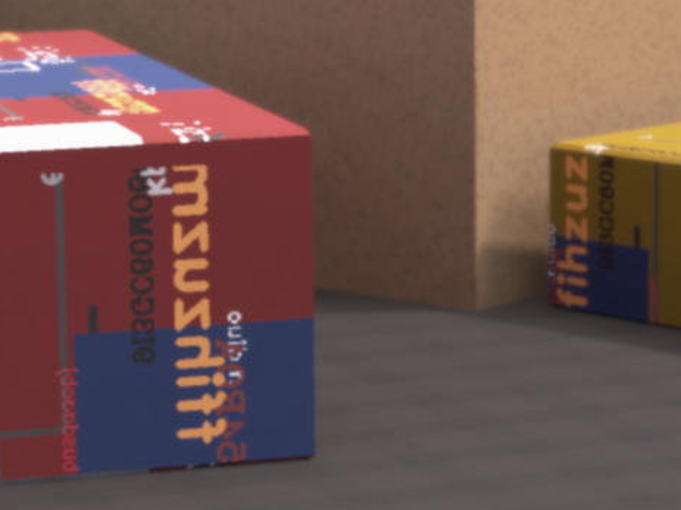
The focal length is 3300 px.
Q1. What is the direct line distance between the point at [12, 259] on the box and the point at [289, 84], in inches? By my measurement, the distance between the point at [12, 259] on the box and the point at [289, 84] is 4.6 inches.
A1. According to the information above, 4.6 inches.

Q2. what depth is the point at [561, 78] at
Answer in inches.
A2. The depth is 17.7 inches.

